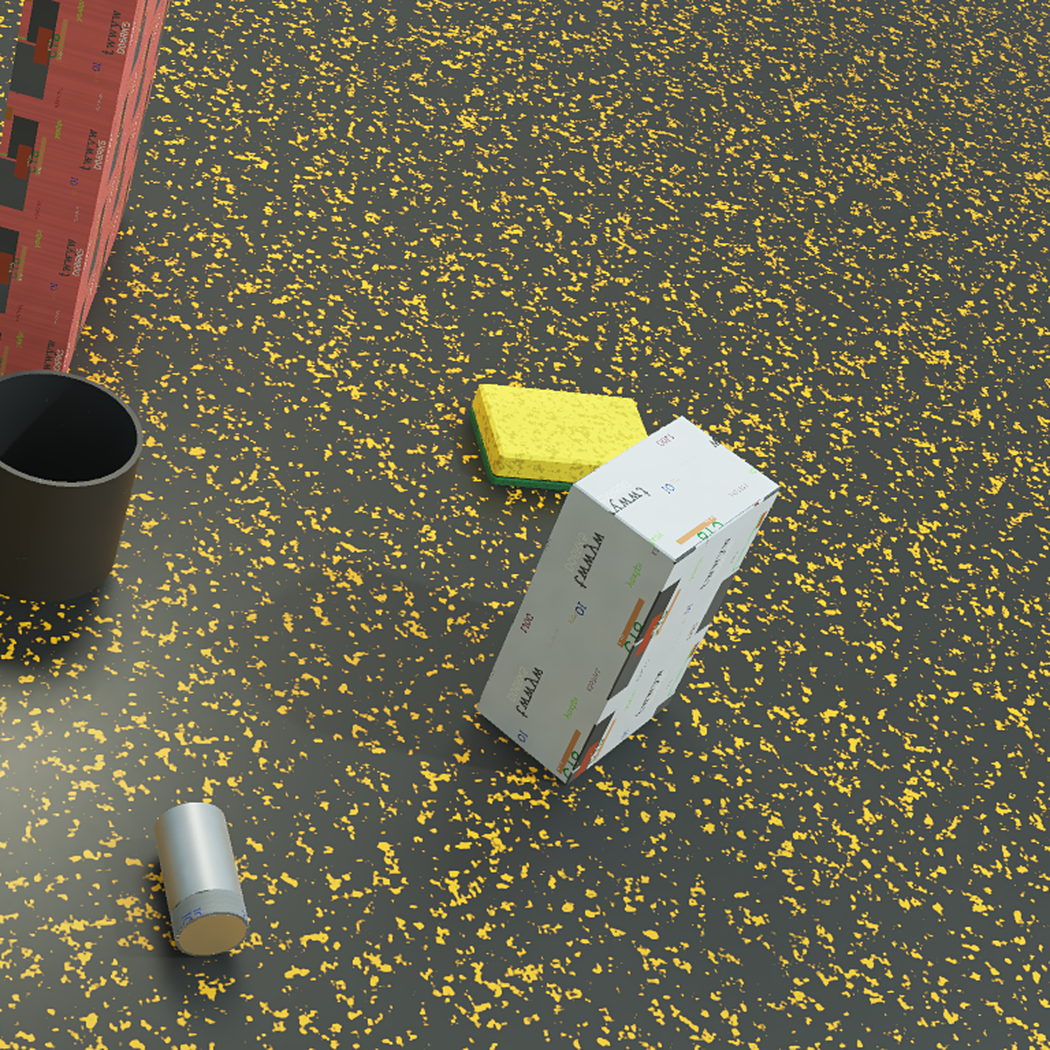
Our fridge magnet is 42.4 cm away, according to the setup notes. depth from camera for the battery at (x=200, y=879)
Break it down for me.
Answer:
Physical span ≈ 6.8 cm
Edges: (183, 804), (216, 953)
Span in pixels = sqrt((216 - 183)^2 + (953 - 804)^2) = 153 px
Focal length ≈ 2080 px
Distance from the camera = focal length * physical span / span in pixels = 2080 * 6.8 / 153 = 92.4 cm
